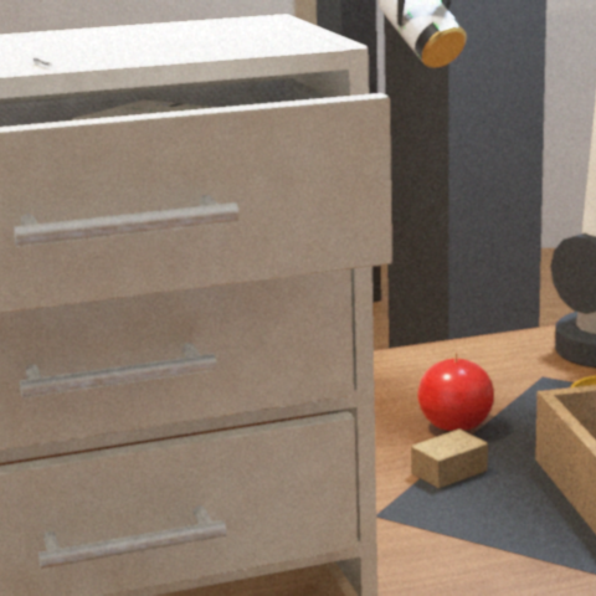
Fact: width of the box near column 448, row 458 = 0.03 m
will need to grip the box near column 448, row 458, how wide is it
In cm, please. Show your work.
Physical span ~ 3.0 cm, as given
There's nothing to calculate: the width is 3.0 cm.
